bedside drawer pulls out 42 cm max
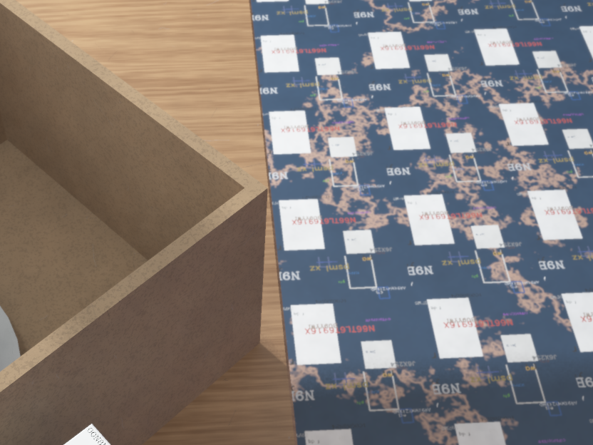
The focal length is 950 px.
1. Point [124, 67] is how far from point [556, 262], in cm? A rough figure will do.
94
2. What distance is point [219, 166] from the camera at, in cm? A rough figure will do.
57
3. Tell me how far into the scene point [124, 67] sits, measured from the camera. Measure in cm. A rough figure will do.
87
